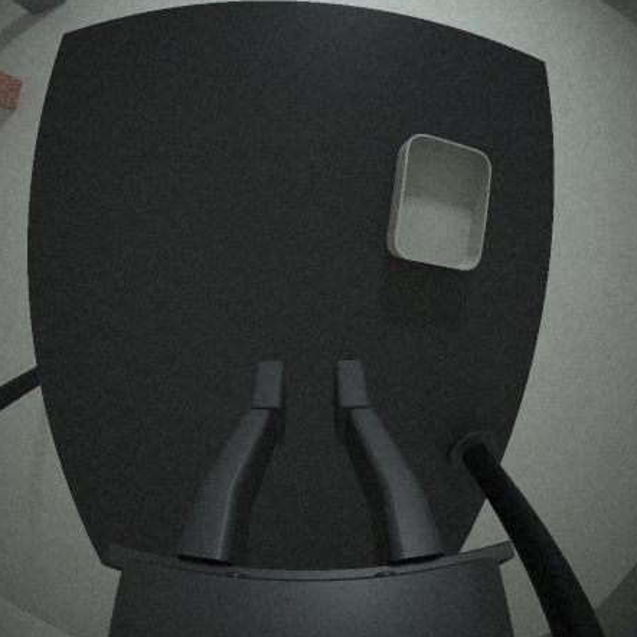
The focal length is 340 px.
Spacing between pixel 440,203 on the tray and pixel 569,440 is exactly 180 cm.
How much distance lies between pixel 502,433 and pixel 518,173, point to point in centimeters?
about 44.3 cm
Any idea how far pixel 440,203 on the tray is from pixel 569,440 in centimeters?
180 cm
